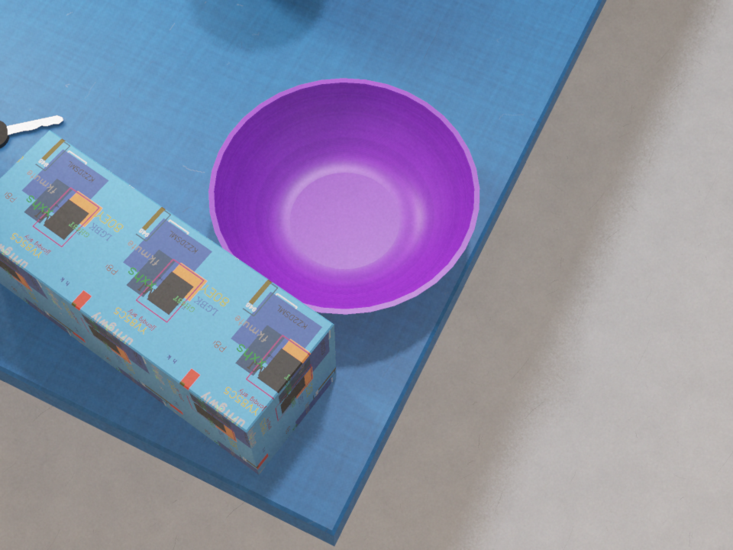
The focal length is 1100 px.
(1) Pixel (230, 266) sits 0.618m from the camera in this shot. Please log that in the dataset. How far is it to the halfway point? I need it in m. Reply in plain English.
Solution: Going by the figure you gave, it's 0.309m.
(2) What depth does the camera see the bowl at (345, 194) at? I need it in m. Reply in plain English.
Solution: It's 0.73m away.
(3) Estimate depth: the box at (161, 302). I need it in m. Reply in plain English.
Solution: 0.608m.
